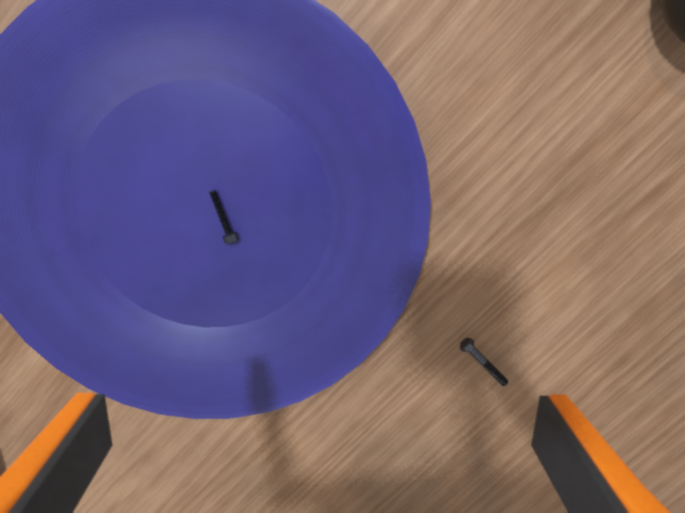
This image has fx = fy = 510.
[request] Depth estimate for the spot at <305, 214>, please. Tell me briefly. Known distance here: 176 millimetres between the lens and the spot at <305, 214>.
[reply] Depth: 176 millimetres.
